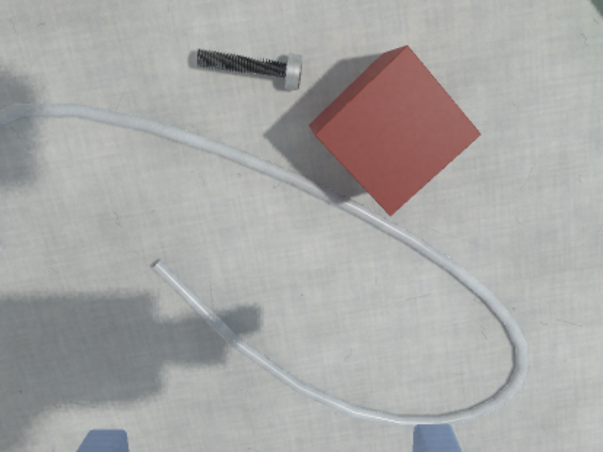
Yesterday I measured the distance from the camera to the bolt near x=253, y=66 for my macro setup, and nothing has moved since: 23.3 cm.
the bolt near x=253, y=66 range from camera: 23.3 cm
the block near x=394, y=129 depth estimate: 20 cm
